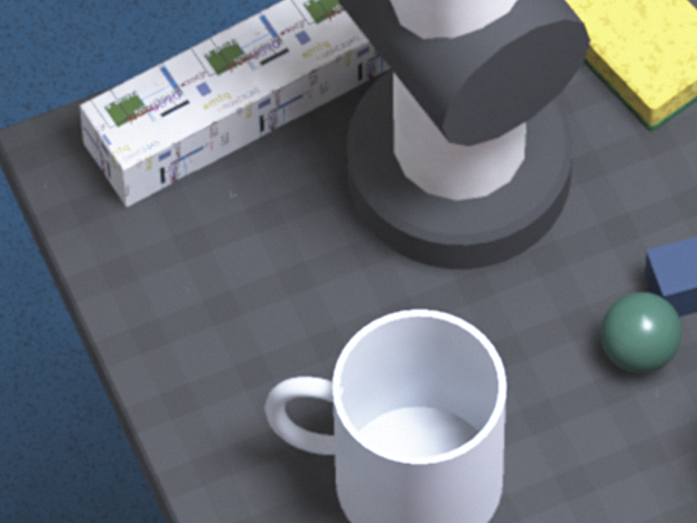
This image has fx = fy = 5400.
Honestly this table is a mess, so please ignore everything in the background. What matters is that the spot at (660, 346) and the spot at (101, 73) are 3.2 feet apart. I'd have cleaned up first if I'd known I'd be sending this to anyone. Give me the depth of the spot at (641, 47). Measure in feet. 7.5
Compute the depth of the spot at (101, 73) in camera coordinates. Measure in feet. 10.3
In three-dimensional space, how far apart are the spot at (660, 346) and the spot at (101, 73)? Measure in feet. 3.2
